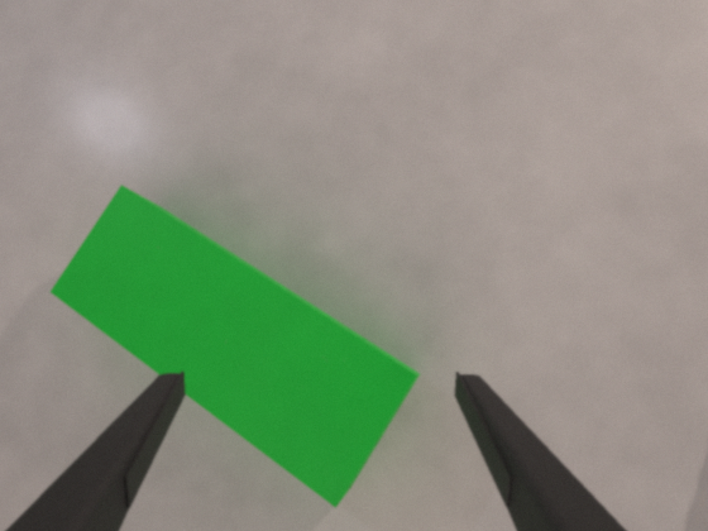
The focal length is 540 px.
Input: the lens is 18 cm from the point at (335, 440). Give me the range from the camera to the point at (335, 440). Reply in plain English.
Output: The camera is separated from the point at (335, 440) by 18 cm.
